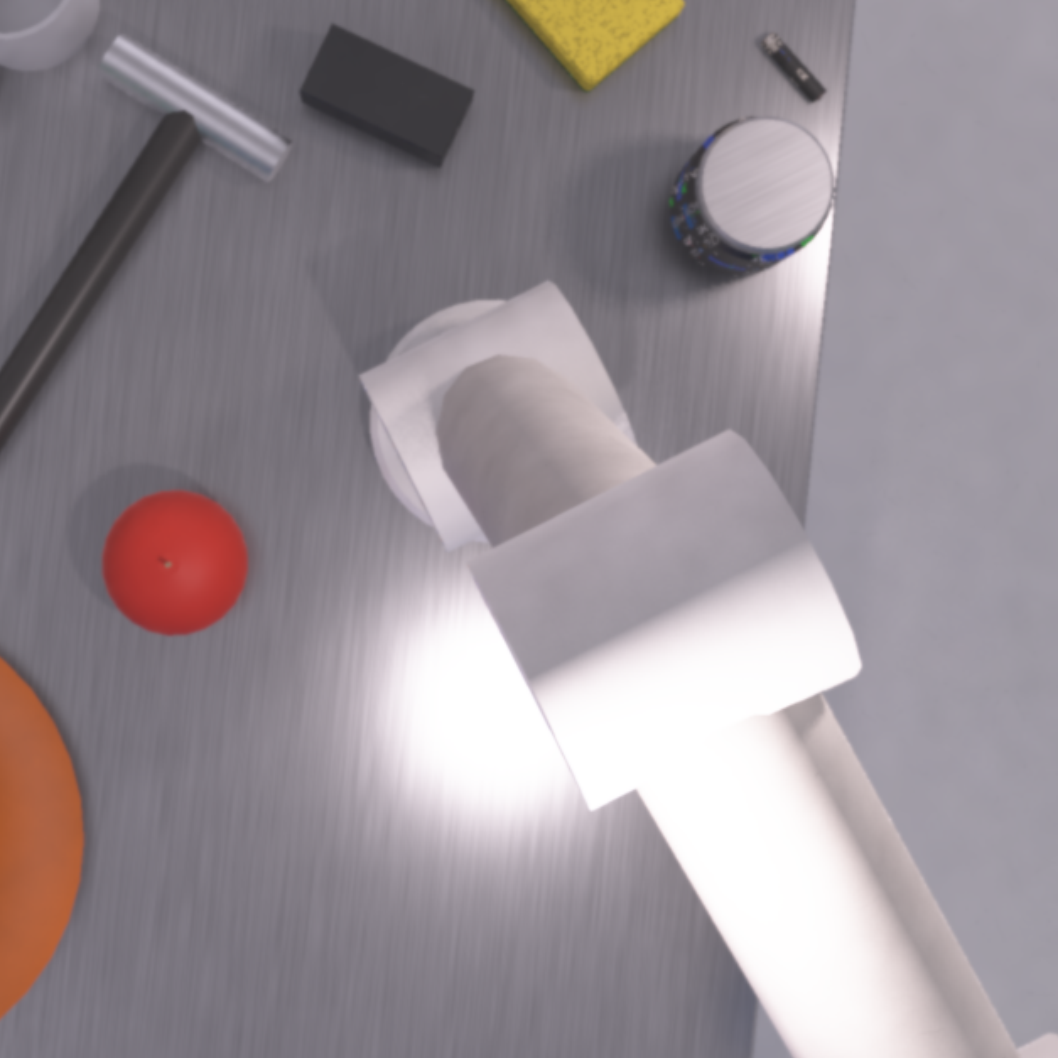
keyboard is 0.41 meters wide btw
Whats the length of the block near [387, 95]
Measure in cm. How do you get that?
Depth: about 127.4 cm
Edge pixels: (315, 61), (458, 129)
Size in the image = sqrt((458 - 315)^2 + (129 - 61)^2) = 158 px
Focal length: about 2380 px
Real size = depth * size in the image / focal length = 127.4 * 158 / 2380 = 8.5 cm
